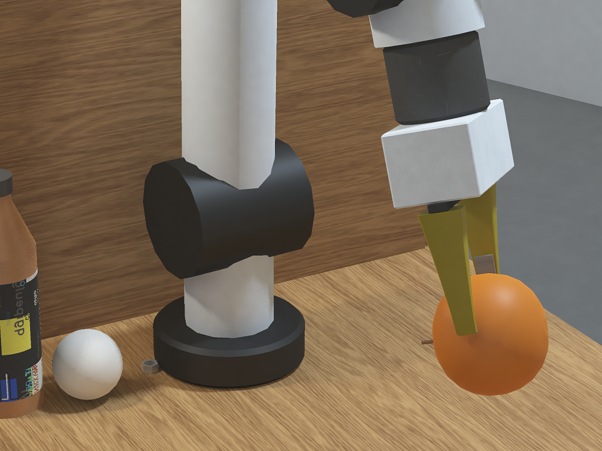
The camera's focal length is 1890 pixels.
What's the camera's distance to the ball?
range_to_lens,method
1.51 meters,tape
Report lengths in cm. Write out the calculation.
Distance = 151.0 cm (given)
There's nothing to calculate: the depth is 151.0 cm.
